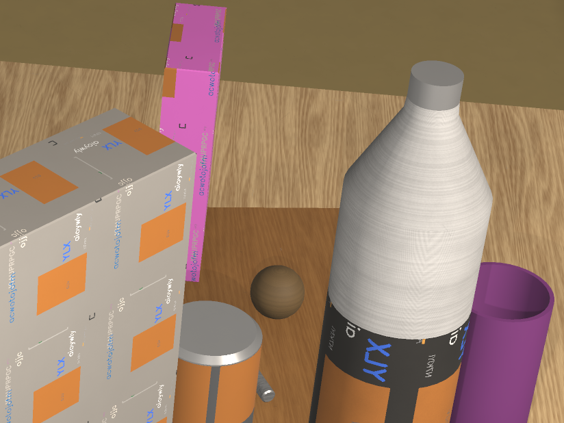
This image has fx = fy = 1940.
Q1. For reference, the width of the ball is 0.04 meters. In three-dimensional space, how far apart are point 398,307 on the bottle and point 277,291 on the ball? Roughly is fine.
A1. 0.27 meters

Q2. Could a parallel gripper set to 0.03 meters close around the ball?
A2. no

